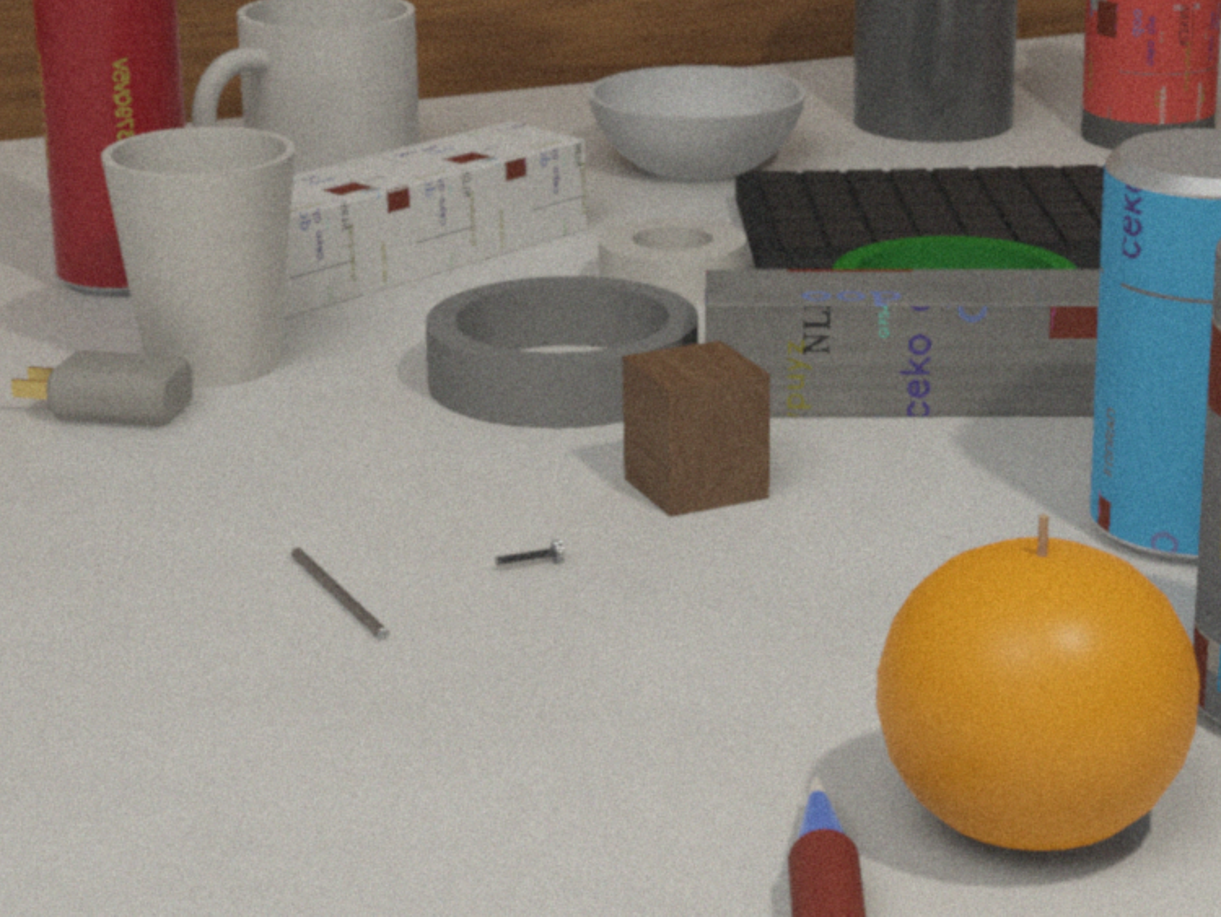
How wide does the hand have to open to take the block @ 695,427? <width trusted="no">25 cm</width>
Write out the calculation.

Distance ≈ 88.0 cm
Edges: (625, 430), (769, 427)
Apparent span = √((769 − 625)² + (430 − 427)²) = 144 px
Focal length ≈ 2760 px
True span = distance × apparent span ÷ focal length = 88.0 × 144 ÷ 2760 = 4.6 cm
